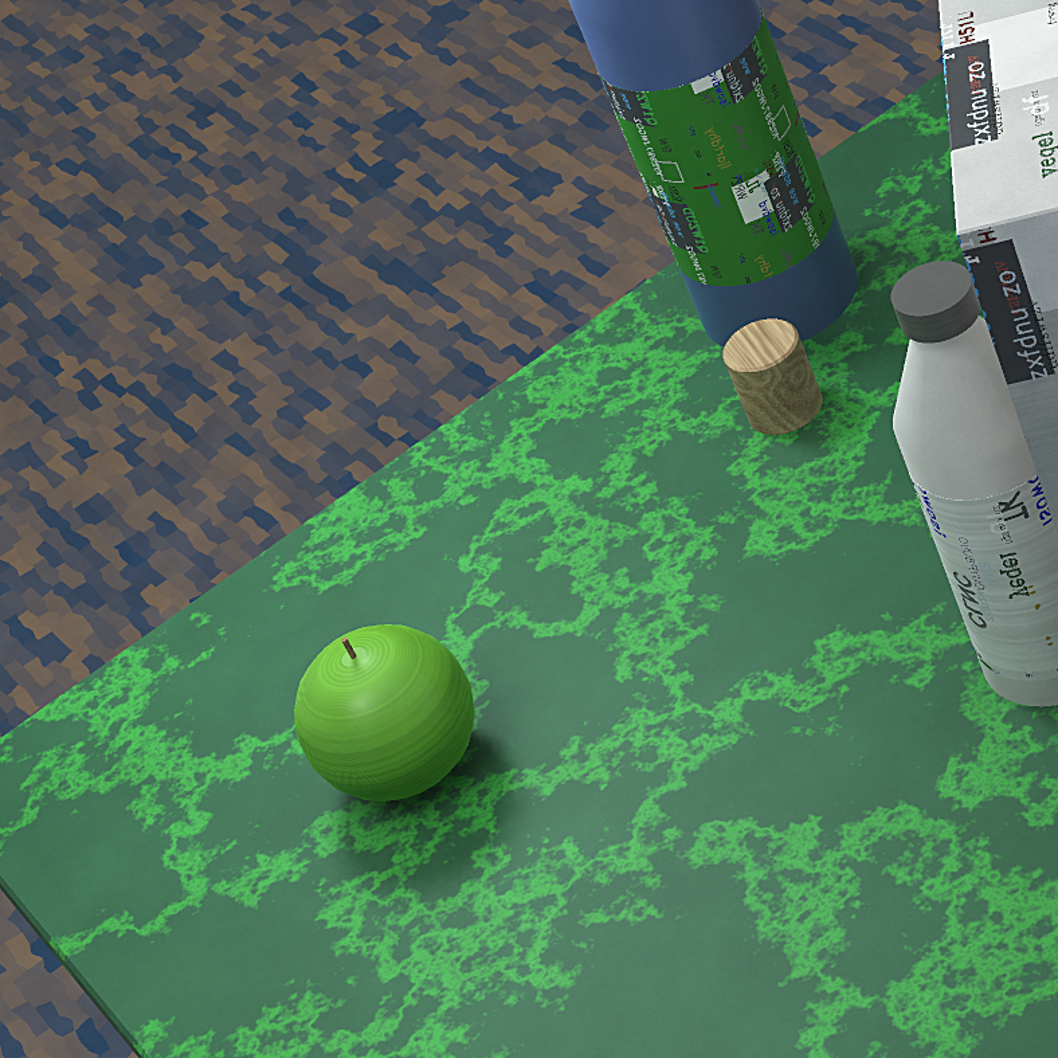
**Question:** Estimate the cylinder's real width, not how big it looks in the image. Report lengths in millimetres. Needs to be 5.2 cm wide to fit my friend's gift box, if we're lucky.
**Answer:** 33 mm

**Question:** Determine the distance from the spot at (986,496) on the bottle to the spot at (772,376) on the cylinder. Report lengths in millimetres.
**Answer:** 240 mm

